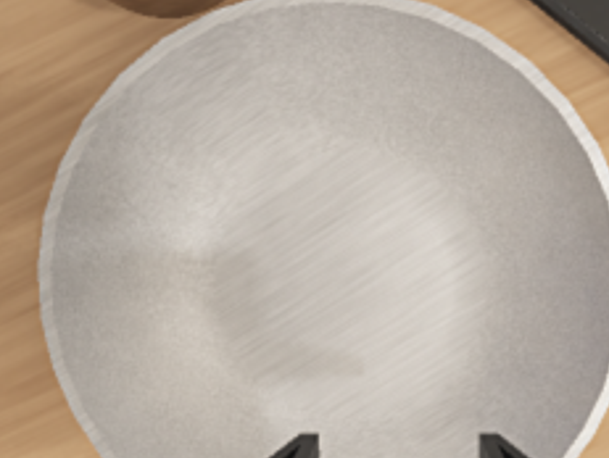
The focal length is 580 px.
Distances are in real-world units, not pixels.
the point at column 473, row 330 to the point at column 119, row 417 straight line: 10 cm
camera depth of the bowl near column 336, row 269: 17.2 cm
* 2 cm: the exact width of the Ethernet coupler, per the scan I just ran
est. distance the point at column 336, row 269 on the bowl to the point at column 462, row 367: 4.8 cm
